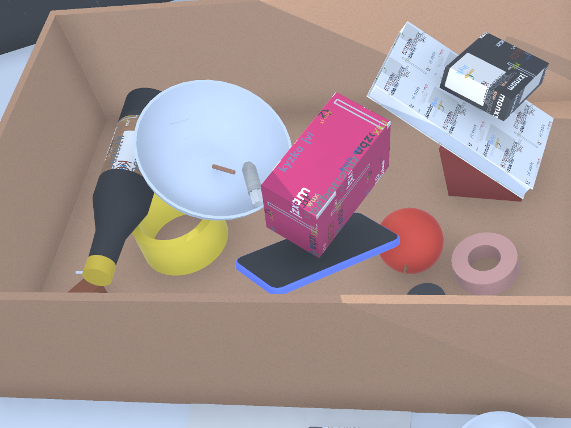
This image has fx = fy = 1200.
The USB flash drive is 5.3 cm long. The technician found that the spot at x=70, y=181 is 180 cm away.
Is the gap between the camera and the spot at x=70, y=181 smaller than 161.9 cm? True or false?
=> false
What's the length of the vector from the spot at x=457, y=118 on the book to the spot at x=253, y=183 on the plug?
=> about 27.8 cm
